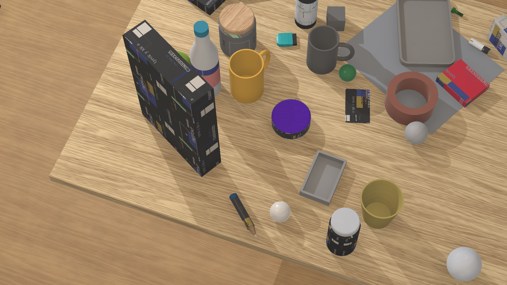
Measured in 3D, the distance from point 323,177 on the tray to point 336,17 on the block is 0.39 meters.
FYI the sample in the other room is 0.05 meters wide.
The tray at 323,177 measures 0.07 meters across.
